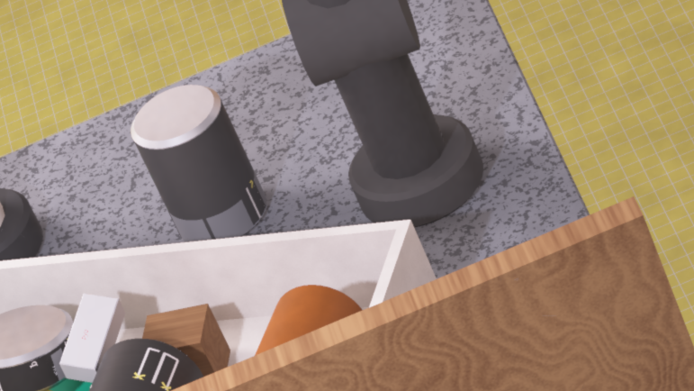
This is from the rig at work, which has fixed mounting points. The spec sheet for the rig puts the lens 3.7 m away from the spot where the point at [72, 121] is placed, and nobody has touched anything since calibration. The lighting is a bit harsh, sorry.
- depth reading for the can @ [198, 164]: 2.15 m
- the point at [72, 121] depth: 3.7 m
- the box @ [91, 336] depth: 2.06 m
